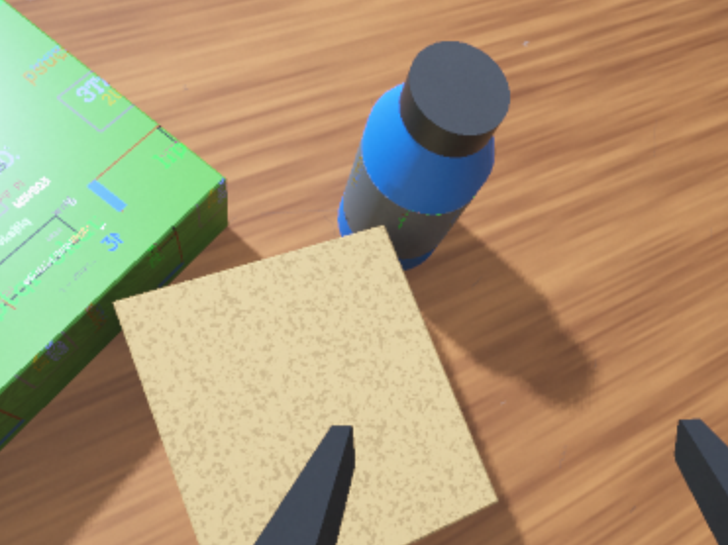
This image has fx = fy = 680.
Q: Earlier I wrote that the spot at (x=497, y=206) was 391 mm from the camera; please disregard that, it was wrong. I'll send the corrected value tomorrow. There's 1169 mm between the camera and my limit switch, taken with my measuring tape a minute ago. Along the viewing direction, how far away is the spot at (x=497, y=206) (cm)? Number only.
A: 29.7
